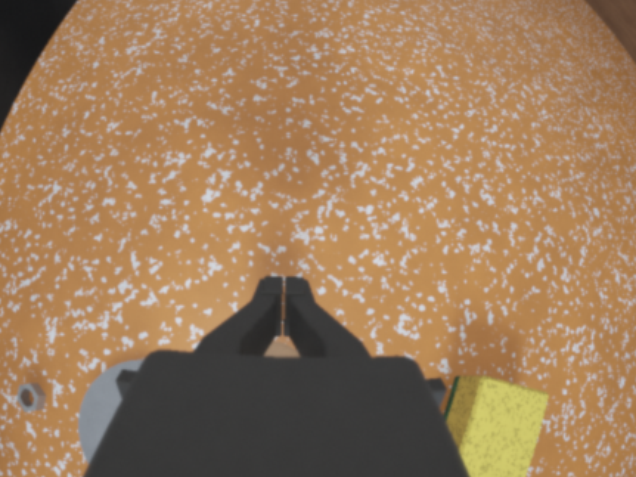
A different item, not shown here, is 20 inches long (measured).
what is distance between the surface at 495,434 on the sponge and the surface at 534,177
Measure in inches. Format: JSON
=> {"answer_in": 9.1}
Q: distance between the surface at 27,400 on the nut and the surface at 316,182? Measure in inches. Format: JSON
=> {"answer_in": 10.4}
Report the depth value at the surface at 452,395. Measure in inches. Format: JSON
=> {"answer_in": 7.7}
